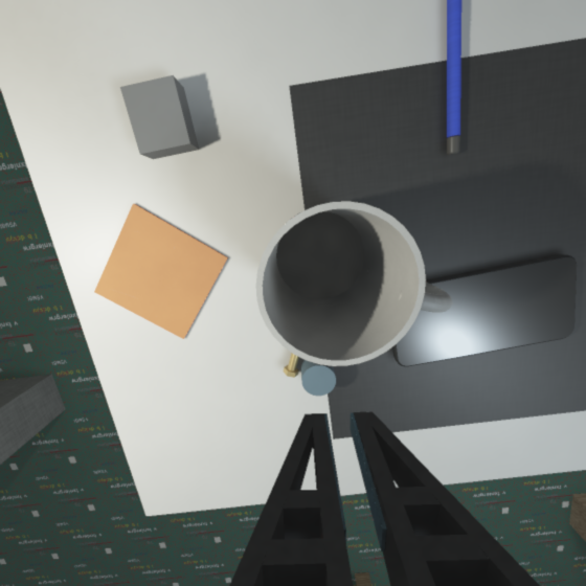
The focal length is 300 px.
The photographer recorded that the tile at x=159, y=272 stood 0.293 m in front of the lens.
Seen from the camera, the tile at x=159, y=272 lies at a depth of 0.293 m.
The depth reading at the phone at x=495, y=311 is 0.295 m.
